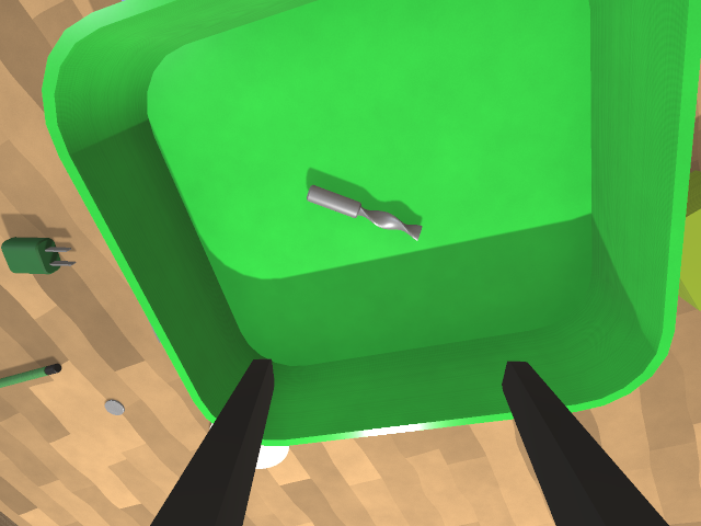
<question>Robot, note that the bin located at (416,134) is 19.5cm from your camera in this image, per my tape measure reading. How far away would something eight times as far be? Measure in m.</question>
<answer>1.56 m</answer>
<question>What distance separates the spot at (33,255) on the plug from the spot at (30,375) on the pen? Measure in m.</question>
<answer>0.113 m</answer>
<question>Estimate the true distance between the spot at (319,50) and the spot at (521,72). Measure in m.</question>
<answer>0.096 m</answer>
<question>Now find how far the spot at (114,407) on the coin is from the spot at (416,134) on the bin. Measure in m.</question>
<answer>0.299 m</answer>
